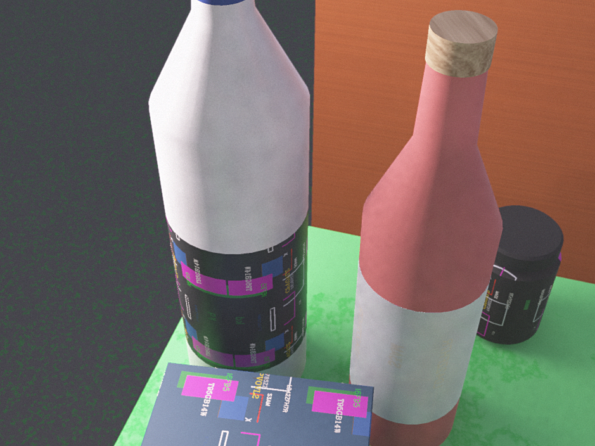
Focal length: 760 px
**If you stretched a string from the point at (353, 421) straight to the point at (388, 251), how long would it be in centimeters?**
11.4 cm.

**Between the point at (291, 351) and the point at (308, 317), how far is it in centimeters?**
8.2 cm.

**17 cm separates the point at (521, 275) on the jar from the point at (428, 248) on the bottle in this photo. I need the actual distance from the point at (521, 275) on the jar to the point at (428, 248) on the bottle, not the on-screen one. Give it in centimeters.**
17 cm.

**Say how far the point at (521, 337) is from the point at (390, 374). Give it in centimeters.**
16.1 cm.

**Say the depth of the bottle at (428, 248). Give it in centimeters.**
38.4 cm.

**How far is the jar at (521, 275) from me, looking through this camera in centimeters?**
52.7 cm.

